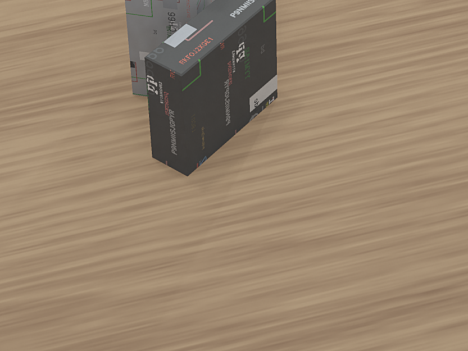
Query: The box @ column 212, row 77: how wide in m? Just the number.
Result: 0.096
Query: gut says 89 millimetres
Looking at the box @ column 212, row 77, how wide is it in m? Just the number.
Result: 0.096
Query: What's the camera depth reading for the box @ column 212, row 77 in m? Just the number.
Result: 1.089
